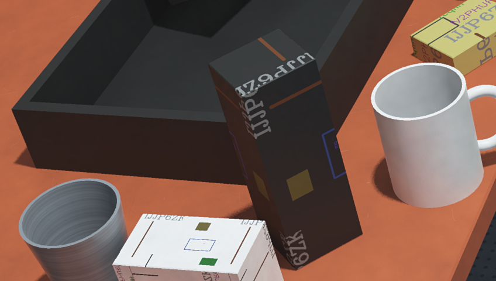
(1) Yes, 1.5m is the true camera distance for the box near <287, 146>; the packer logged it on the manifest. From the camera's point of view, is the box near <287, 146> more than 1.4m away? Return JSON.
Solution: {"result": true}
